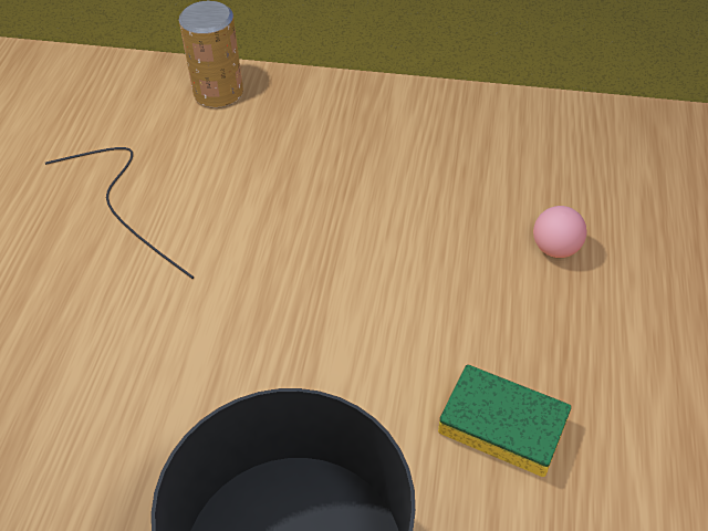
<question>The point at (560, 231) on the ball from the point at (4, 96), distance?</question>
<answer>74.4 cm.</answer>
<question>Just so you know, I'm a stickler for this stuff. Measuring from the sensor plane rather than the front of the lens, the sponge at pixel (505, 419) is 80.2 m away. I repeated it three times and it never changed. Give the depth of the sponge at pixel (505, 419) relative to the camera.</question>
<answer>80.2 m can't be right. It looks like about 80.2 cm.</answer>
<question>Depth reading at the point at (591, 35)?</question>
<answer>228.2 cm.</answer>
